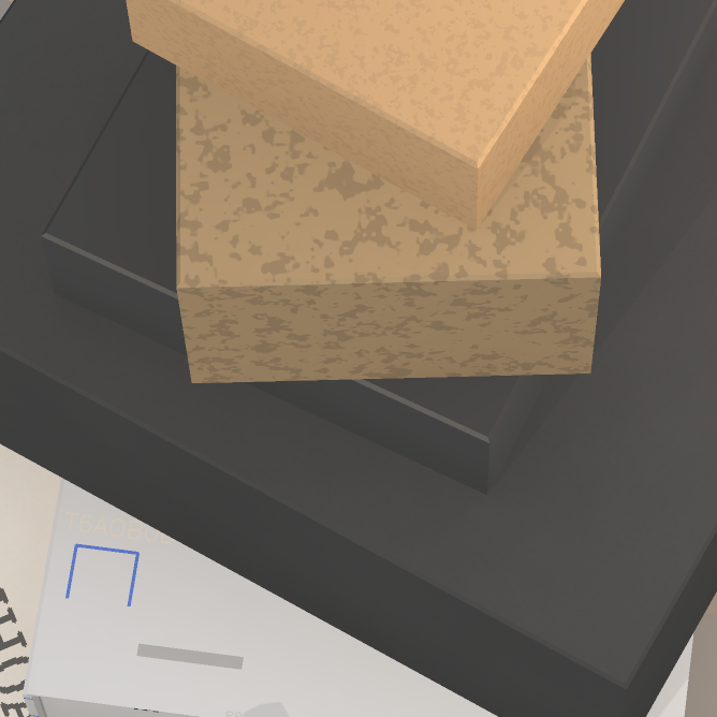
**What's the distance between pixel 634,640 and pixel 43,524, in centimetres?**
17 centimeters

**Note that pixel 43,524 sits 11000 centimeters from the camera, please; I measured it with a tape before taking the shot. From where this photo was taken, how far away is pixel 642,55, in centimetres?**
78 centimeters

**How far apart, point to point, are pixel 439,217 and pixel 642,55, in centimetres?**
9 centimeters

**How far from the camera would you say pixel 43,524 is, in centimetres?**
About 89 centimeters, going by the photo. Is 11000 centimeters a typo?

